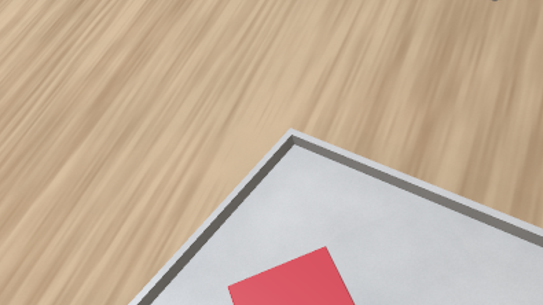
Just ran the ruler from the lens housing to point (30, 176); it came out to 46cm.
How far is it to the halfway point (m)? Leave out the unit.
0.23

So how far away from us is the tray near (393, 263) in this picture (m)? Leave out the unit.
0.35

